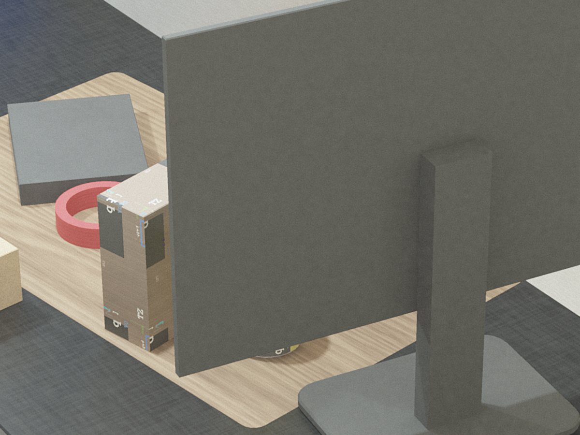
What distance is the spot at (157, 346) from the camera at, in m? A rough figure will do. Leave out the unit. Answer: 2.1
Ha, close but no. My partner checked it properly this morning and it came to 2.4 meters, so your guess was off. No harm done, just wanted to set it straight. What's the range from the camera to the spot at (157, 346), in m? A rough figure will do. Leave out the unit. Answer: 2.4
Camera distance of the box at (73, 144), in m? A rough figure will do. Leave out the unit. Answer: 2.7
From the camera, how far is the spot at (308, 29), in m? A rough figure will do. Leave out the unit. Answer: 2
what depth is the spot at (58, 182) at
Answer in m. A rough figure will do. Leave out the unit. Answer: 2.7
